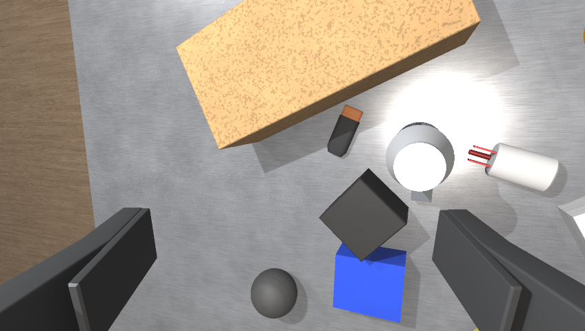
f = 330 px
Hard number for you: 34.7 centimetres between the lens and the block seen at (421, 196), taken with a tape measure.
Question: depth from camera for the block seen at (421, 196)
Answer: 34.7 centimetres.

